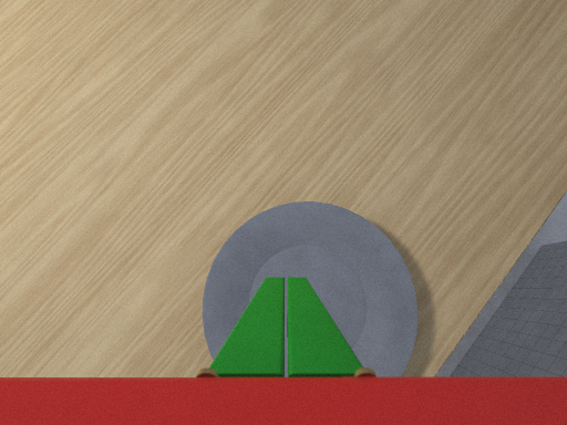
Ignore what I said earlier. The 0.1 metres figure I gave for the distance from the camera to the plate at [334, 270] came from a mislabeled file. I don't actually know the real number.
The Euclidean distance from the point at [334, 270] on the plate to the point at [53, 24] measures 0.601 metres.
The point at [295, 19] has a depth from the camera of 0.471 metres.
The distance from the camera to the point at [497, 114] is 0.407 metres.
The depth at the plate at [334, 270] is 0.371 metres.
